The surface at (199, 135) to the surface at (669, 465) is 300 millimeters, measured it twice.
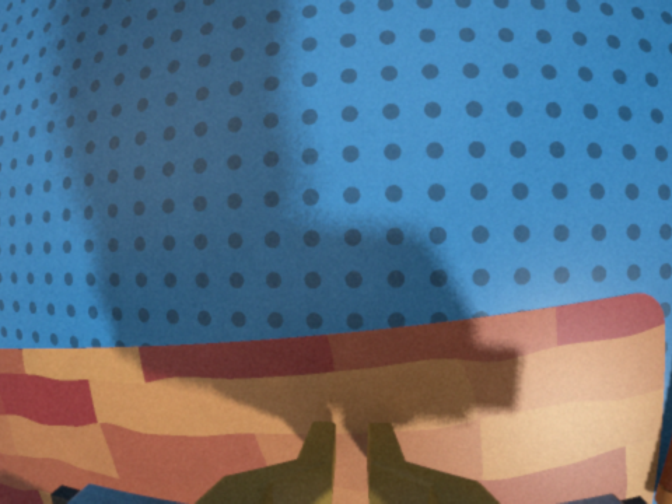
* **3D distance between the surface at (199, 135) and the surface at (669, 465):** 300 millimeters
